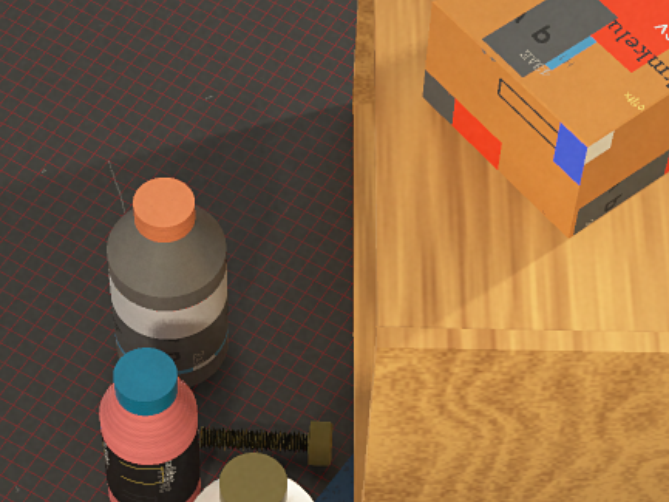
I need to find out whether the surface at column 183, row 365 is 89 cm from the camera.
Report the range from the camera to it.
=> around 111.9 cm
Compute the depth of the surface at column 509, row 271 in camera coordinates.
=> around 88.2 cm
